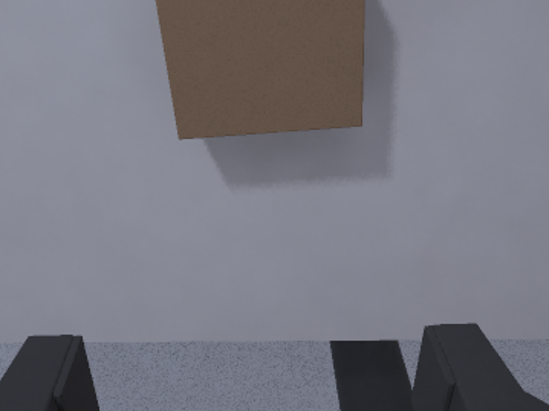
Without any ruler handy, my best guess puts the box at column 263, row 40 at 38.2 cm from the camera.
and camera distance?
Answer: 30 cm
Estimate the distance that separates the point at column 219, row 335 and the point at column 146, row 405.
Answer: 106.7 cm
